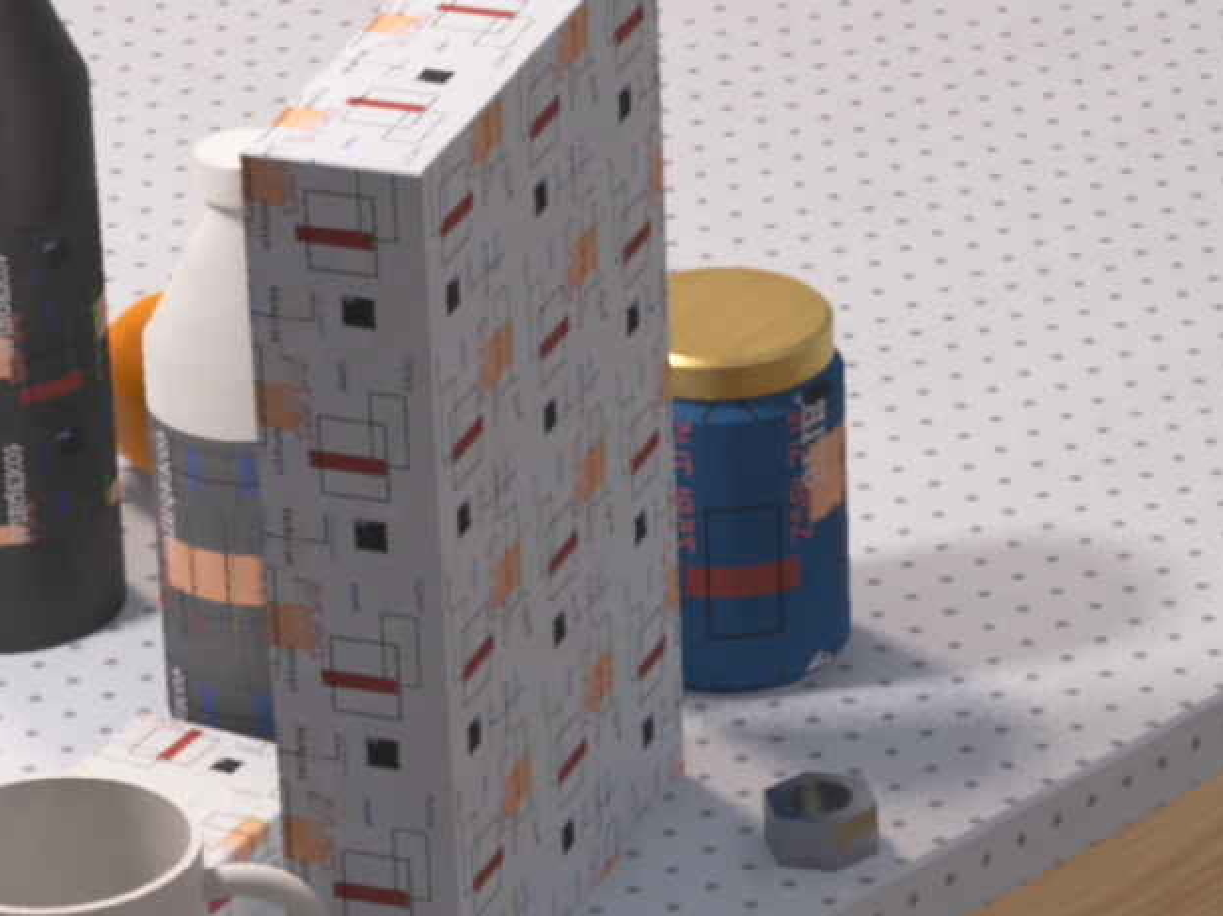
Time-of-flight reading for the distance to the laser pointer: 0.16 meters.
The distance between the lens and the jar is 2.56 meters.
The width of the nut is 0.03 meters.
